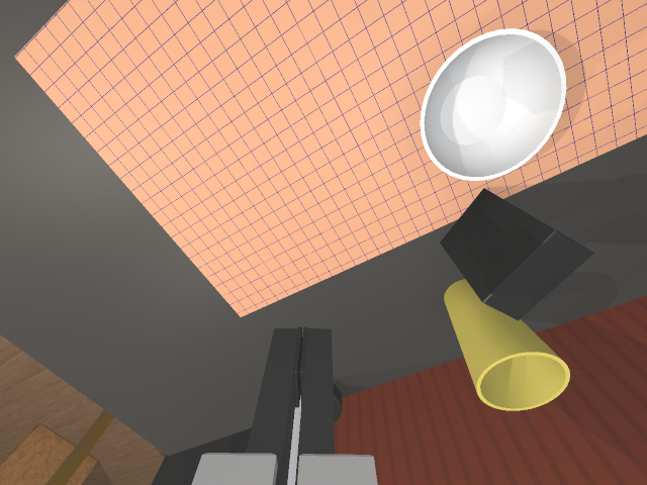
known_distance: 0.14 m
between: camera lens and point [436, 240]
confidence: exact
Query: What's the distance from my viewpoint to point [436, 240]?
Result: 0.14 m
